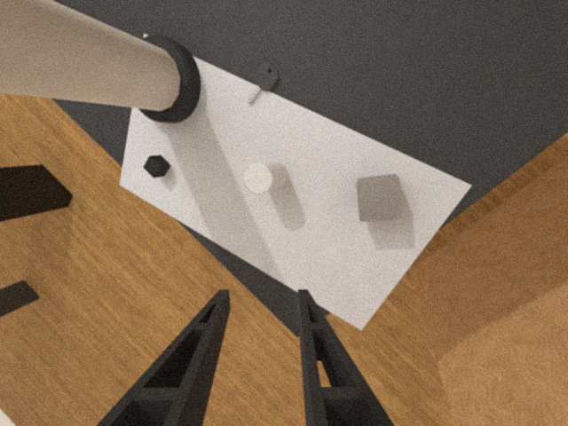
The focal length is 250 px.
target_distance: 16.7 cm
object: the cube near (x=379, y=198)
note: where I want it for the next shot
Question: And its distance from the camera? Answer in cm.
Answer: 22.4 cm

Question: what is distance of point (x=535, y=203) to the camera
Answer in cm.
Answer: 70.2 cm

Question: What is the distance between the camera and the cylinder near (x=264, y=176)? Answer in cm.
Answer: 24.2 cm

